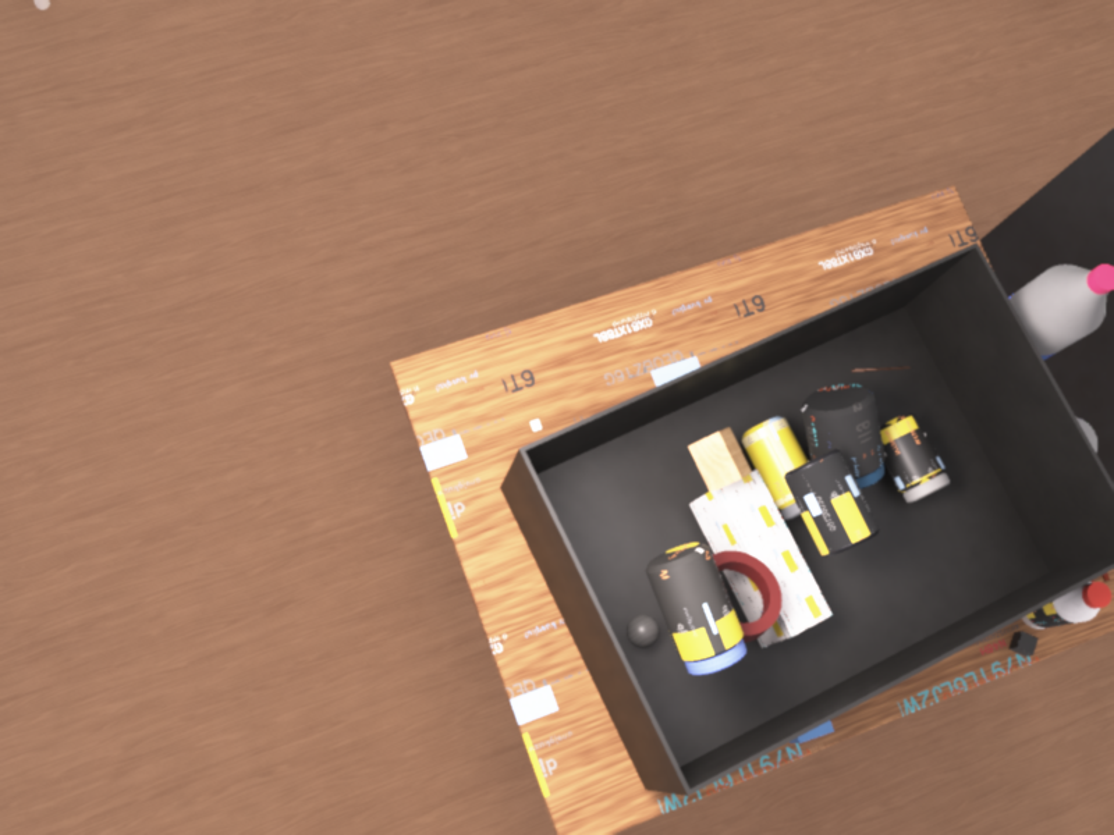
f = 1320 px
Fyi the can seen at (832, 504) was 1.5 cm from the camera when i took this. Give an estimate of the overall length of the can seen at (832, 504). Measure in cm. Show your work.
1.5 cm can't be right, so I'll go by the picture.
Depth ~ 152.1 cm
Opposite edges: (810, 461), (852, 545)
Size in pixels = sqrt((852 - 810)**2 + (545 - 461)**2) = 94 px
Physical size = depth * size in pixels / focal length = 152.1 * 94 / 1320 = 10.8 cm
